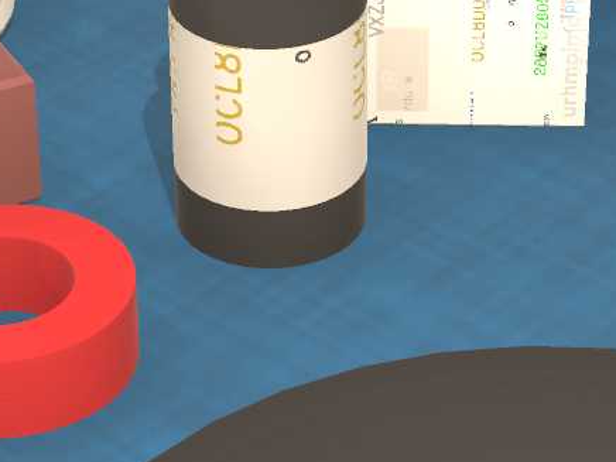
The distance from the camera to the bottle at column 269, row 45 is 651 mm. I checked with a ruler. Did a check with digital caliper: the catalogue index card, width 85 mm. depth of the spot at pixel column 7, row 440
632 mm.

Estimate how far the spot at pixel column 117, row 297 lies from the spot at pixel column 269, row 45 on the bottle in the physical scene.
63 mm.

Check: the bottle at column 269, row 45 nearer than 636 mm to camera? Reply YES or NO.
NO.

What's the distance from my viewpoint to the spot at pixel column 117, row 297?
640 mm.

